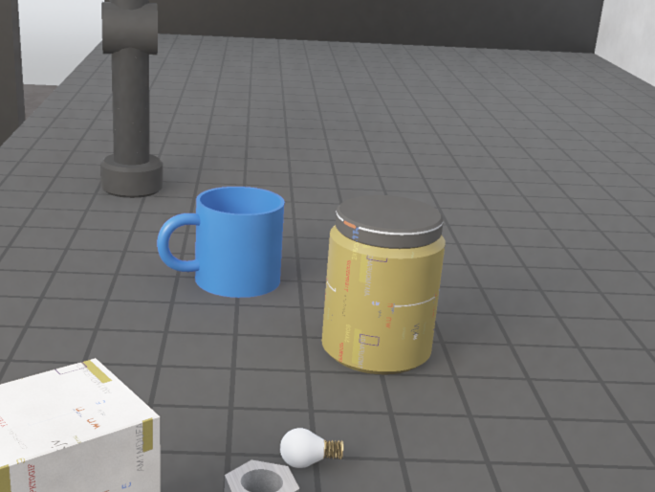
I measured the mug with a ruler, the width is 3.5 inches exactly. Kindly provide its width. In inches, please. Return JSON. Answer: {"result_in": 3.5}
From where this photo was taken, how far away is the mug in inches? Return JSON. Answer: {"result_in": 25.9}
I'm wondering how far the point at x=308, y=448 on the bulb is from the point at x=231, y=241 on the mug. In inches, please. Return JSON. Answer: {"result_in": 8.7}
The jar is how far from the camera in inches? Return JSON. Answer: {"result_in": 21.7}
